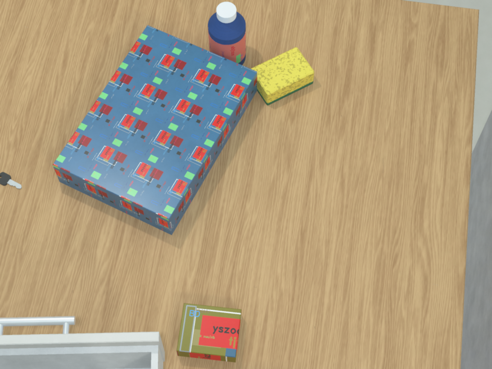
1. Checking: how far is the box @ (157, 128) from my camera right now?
Approx. 1.36 m
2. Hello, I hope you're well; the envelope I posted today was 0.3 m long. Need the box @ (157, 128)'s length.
Approx. 0.28 m
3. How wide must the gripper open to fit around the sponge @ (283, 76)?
Approx. 0.06 m
